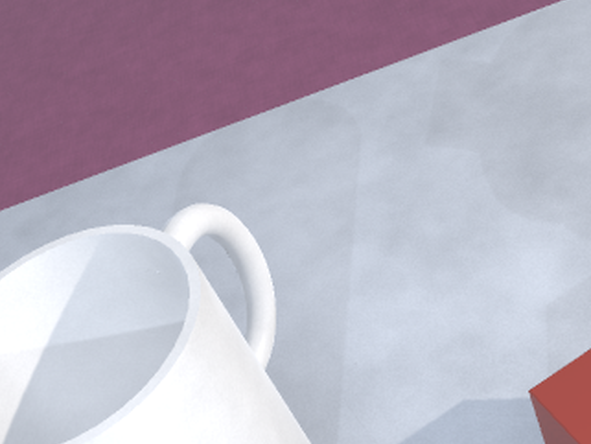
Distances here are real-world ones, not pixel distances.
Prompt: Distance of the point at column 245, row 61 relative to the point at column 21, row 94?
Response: 25.4 in

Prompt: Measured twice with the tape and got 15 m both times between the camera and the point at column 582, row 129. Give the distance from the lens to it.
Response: Roughly 15 in. The 15 m figure must have the wrong number or unit.

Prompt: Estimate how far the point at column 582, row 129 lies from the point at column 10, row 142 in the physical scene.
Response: 88.4 in

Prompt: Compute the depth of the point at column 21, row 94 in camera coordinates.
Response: 103.6 in

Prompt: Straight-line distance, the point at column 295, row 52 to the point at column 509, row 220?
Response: 78.6 in

